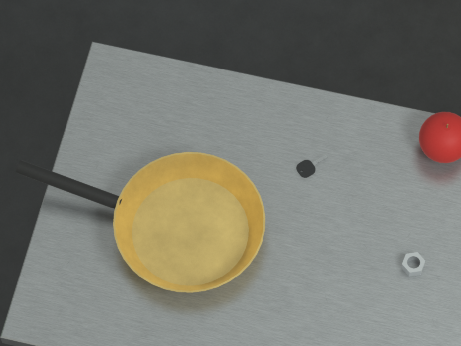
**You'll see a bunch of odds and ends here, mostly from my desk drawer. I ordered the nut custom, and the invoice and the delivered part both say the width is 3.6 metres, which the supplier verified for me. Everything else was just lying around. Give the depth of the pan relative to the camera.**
Roughly 2.92 metres

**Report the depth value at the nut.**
Roughly 2.88 metres

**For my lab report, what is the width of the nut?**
About 0.03 metres, going by the photo. Is 3.6 metres a typo?

